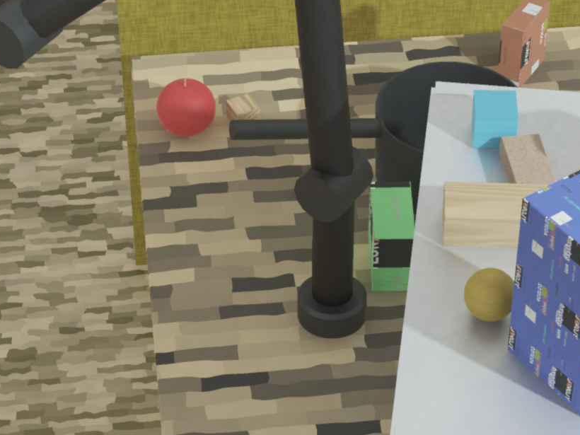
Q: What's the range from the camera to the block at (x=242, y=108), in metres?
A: 2.36 m
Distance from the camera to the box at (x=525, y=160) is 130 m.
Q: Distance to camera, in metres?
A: That 130 m doesn't fit this picture. I'd estimate 1.75 m.
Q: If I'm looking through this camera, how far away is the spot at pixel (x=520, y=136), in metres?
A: 1.77 m
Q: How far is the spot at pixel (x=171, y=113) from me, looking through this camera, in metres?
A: 2.32 m
